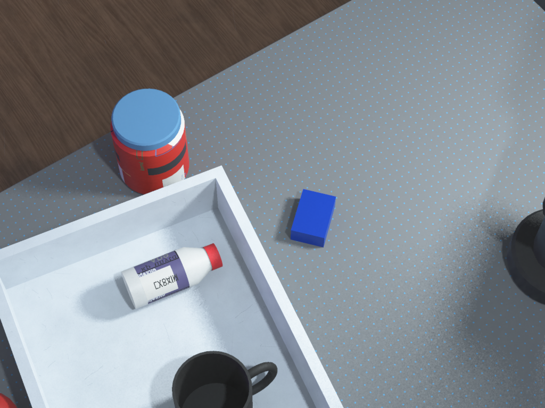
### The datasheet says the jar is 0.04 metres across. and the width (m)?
0.04

